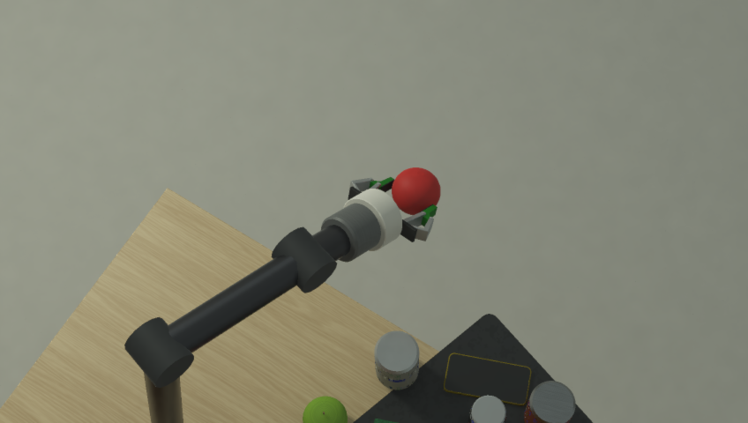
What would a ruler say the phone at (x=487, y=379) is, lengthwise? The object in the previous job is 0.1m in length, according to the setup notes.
0.14m
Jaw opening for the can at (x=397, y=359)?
0.07m
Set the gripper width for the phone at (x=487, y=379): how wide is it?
0.06m
